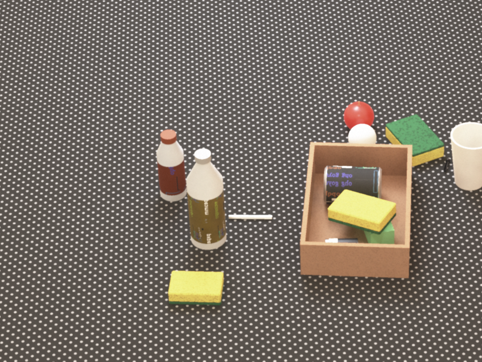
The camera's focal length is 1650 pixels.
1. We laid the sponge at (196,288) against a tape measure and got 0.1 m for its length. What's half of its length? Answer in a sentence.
Going by the figure you gave, it's 0.05 m.
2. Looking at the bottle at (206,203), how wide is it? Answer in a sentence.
The true width of the bottle at (206,203) is 0.07 m.
